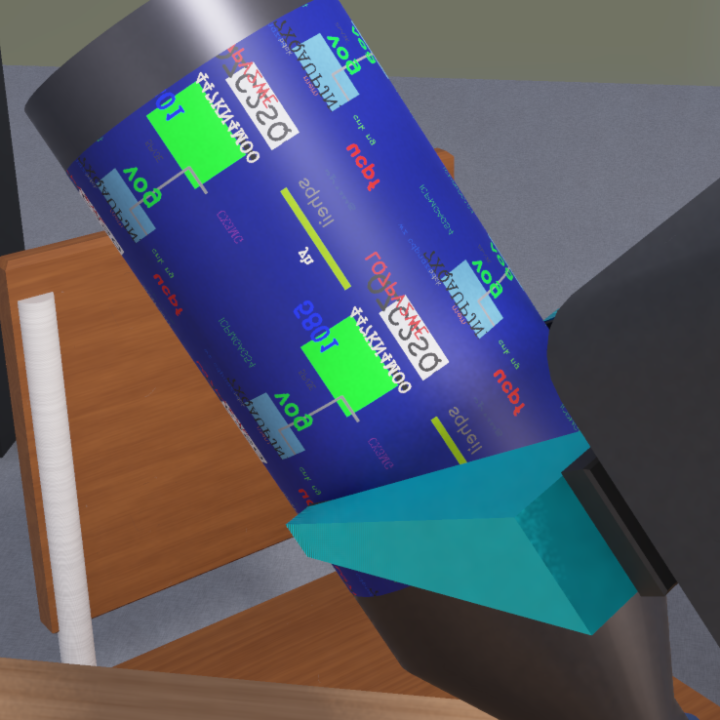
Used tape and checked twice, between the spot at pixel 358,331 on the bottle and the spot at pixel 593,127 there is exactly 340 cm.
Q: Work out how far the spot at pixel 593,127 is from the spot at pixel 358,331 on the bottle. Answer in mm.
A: 3400 millimetres
